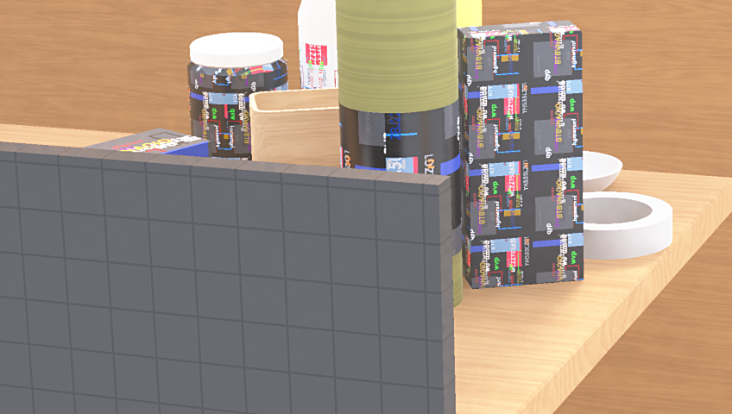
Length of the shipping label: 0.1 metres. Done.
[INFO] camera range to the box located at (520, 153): 1.9 metres.
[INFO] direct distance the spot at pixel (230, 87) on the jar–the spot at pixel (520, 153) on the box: 0.4 metres.
